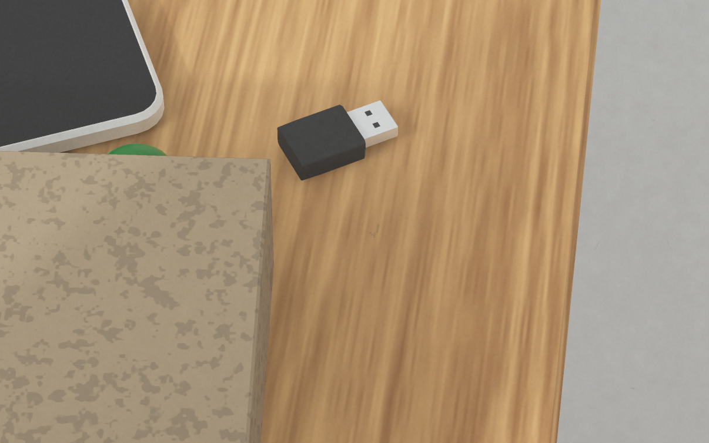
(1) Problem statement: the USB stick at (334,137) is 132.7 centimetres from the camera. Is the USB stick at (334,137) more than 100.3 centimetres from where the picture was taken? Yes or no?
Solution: Yes
